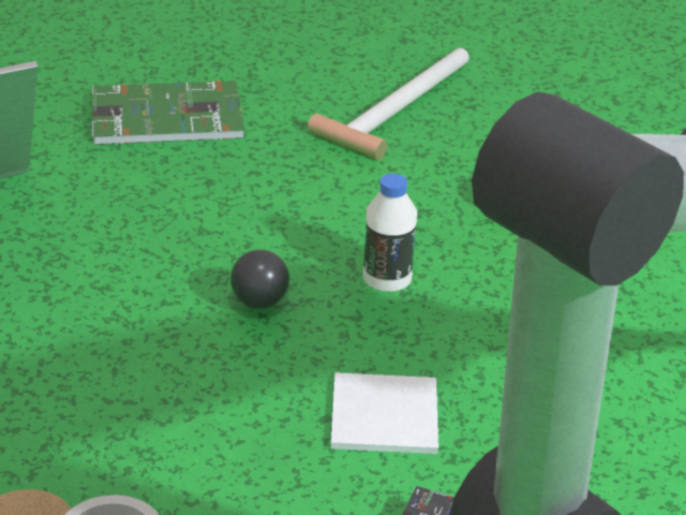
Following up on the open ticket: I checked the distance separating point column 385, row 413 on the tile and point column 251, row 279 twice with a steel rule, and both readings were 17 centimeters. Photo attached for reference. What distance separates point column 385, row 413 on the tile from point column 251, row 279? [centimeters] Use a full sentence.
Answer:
As the crow flies, point column 385, row 413 on the tile to point column 251, row 279 is 17 centimeters.
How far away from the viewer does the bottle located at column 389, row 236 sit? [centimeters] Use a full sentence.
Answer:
Seen from the camera, the bottle located at column 389, row 236 lies at a depth of 123 centimeters.
